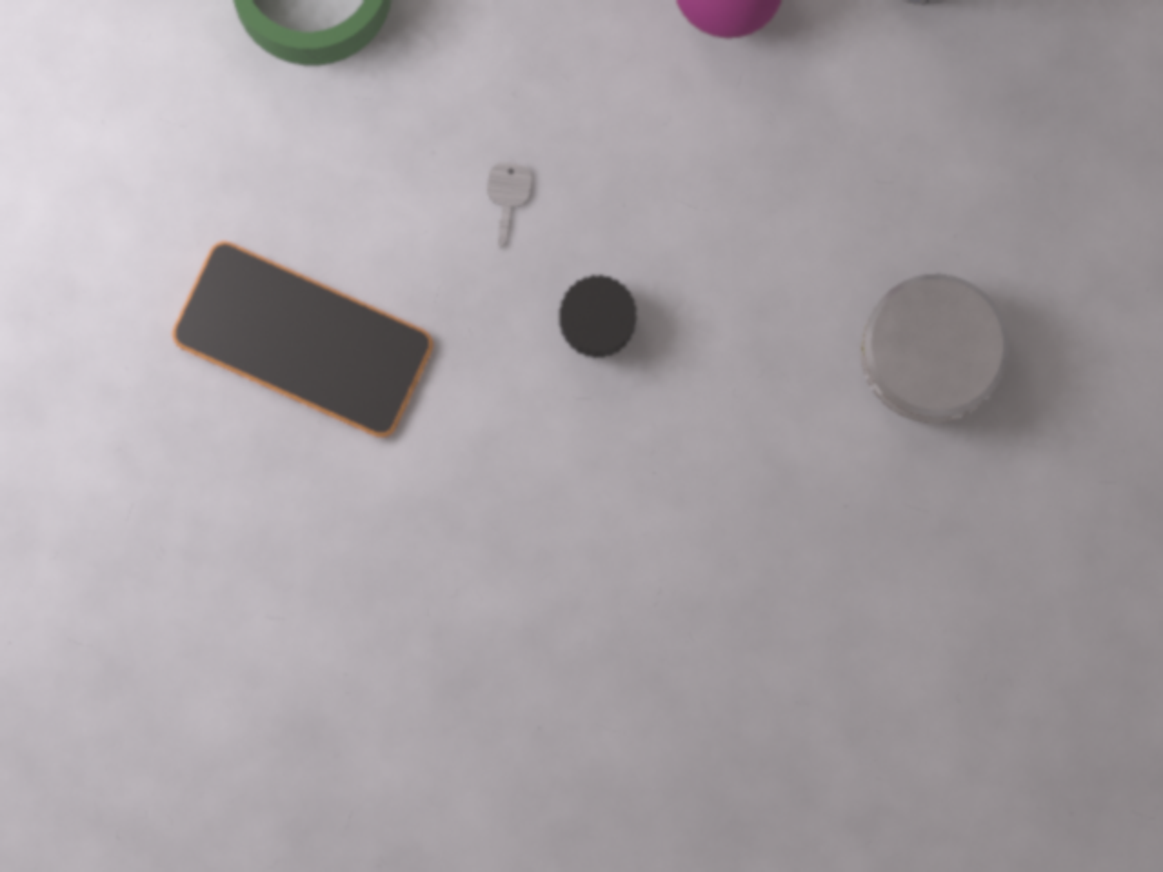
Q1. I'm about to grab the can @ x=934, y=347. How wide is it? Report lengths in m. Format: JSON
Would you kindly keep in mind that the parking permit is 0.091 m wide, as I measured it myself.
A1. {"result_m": 0.09}

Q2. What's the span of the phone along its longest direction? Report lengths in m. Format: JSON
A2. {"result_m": 0.14}

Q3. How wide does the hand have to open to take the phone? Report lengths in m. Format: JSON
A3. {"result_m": 0.07}

